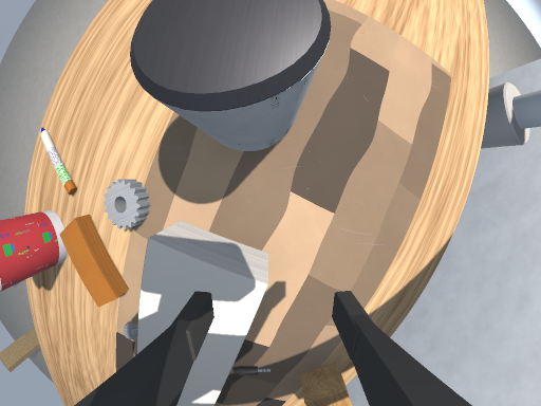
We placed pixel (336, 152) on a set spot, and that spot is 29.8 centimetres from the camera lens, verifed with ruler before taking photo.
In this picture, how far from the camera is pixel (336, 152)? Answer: 29.8 centimetres.
